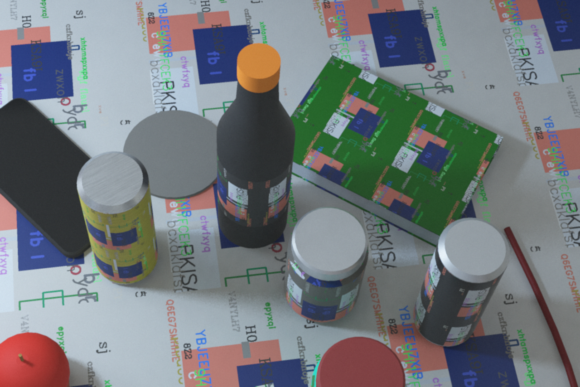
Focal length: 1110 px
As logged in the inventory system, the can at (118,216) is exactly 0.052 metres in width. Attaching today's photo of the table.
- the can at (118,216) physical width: 0.052 metres
